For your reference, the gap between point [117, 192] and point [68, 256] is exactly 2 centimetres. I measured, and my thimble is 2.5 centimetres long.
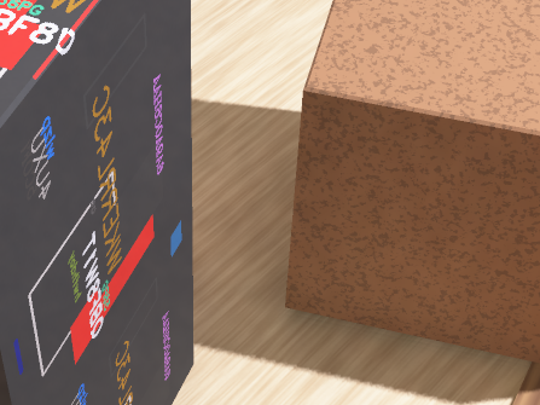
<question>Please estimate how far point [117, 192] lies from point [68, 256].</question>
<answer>2 centimetres</answer>
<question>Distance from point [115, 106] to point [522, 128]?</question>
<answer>10 centimetres</answer>
